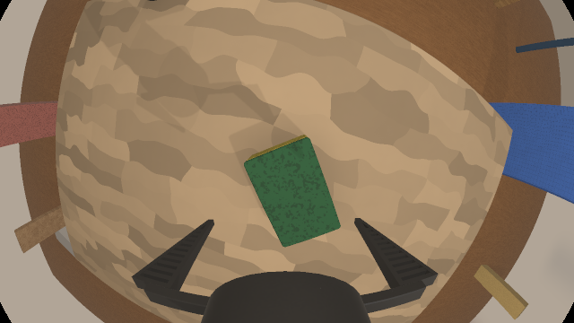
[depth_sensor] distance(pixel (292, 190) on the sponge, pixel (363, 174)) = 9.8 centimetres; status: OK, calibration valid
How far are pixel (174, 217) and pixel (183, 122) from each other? About 13.8 centimetres
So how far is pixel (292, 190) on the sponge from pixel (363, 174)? 9.8 centimetres
